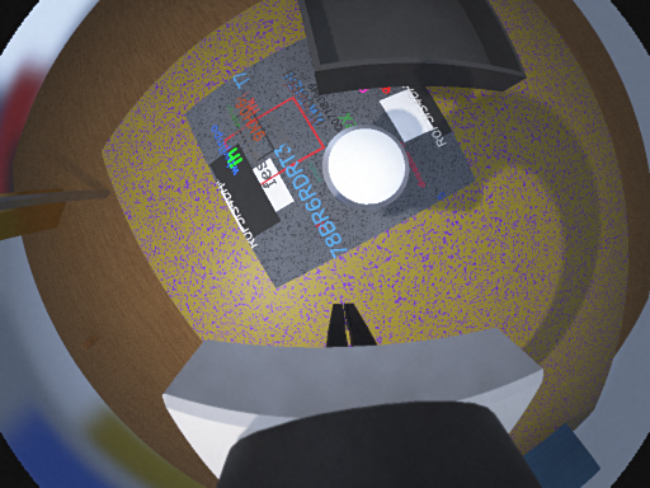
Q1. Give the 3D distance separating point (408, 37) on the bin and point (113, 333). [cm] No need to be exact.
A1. 272

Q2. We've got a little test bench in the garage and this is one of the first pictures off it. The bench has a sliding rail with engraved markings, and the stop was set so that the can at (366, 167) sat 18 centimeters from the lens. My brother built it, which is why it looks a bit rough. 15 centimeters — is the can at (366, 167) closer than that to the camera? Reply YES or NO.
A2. NO.

